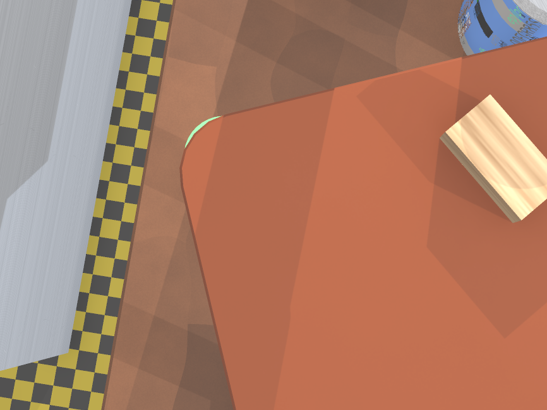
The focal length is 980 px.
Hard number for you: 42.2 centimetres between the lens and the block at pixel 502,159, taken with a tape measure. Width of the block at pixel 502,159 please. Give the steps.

Depth ~ 42.2 cm (from the question)
Edges: (477, 181), (527, 138)
Apparent size = sqrt((527 - 477)**2 + (181 - 138)**2) = 66 px
True size = depth * apparent size / focal length = 42.2 * 66 / 980 = 2.8 cm
